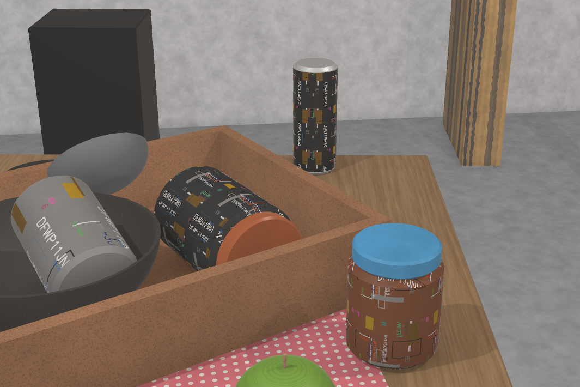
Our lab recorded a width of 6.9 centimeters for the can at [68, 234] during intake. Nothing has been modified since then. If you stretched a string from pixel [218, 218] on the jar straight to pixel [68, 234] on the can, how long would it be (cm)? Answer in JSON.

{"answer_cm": 12}

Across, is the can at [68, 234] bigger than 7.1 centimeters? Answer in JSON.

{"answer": false}

